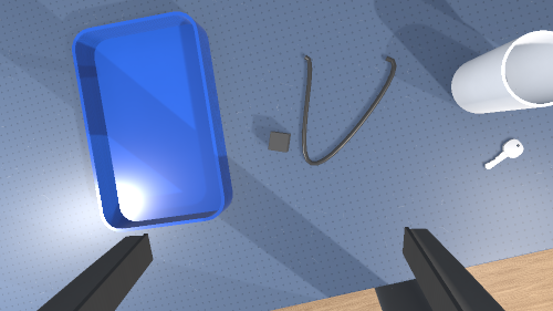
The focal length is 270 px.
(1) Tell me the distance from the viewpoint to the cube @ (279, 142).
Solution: 37 cm
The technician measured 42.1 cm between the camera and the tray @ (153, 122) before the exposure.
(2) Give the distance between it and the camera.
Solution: 42.1 cm
